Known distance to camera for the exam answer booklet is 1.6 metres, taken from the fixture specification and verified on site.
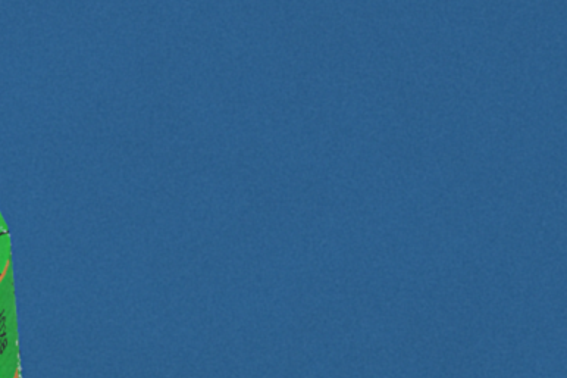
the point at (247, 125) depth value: 1.3 metres.
